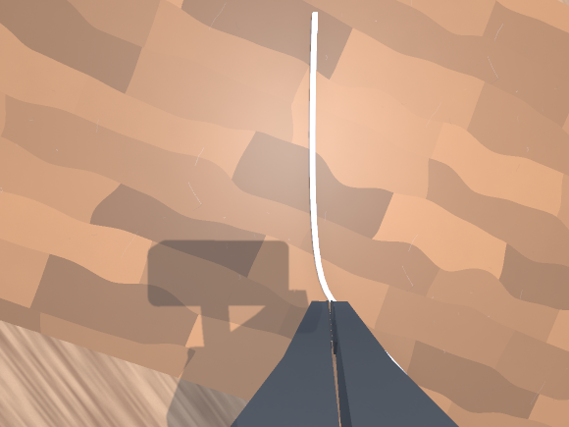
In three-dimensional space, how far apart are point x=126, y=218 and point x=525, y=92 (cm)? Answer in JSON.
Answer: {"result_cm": 28}
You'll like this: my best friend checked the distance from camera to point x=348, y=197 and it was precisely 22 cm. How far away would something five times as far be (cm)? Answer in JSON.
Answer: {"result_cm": 110}
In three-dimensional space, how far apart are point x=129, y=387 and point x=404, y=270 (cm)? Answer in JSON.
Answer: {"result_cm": 20}
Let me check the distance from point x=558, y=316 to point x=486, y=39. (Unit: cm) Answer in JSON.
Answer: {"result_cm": 21}
